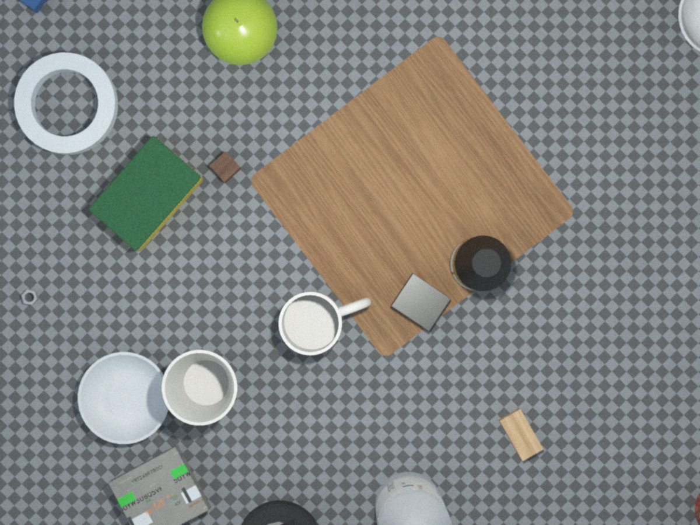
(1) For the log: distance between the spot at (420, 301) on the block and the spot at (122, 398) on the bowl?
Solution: Estimated: 0.36m.
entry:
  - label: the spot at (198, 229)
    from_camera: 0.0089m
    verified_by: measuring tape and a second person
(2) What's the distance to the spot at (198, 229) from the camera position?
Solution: Roughly 1.81m. The 0.0089m figure must have the wrong number or unit.
